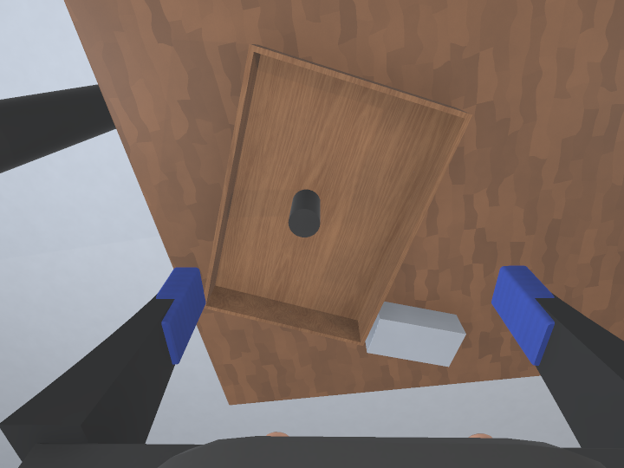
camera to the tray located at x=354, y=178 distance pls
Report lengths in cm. I'd say 35.4 centimeters.
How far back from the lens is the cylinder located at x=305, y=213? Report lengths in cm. Roughly 31.8 centimeters from the viewpoint.
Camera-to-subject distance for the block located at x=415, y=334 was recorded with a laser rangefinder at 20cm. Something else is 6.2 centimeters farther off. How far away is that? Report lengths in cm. It works out to 26.2 centimeters.
